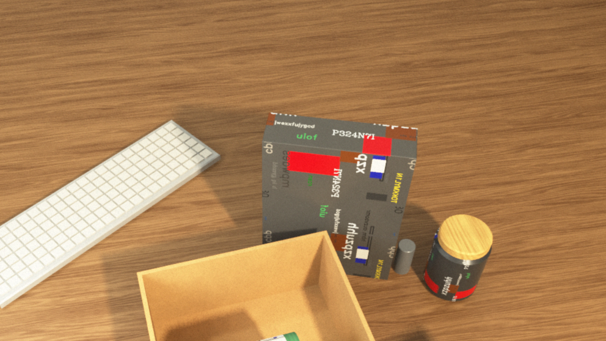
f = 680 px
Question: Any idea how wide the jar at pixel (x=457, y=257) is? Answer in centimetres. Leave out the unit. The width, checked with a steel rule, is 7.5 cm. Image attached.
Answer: 7.5

